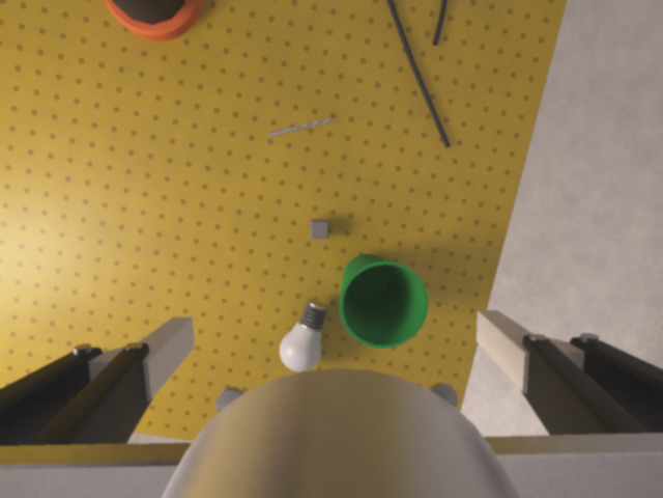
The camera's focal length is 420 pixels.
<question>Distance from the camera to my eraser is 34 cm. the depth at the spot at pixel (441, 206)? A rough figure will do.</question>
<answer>The depth is 45 cm.</answer>
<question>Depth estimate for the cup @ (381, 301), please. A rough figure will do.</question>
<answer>About 44 cm from the camera.</answer>
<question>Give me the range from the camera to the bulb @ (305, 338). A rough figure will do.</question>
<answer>43 cm.</answer>
